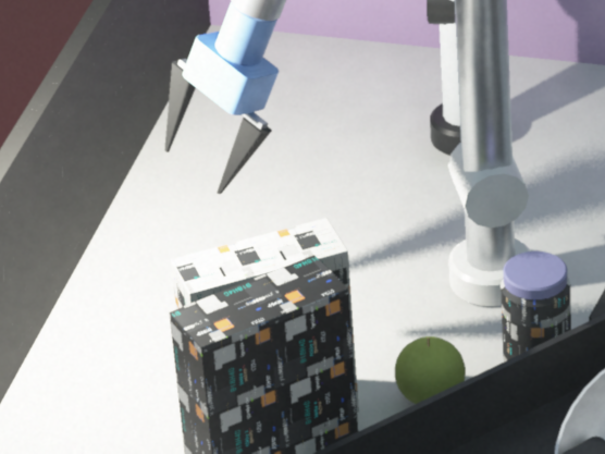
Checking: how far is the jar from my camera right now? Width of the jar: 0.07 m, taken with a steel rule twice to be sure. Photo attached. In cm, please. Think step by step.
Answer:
Real span ≈ 7.0 cm (given)
Edge pixels: (502, 306), (570, 304)
Span in the image = √((570 − 502)² + (306 − 304)²) = 68 px
Focal length ≈ 3000 px
Depth = focal length × real span / span in the image = 3000 × 7.0 / 68 = 308.8 cm
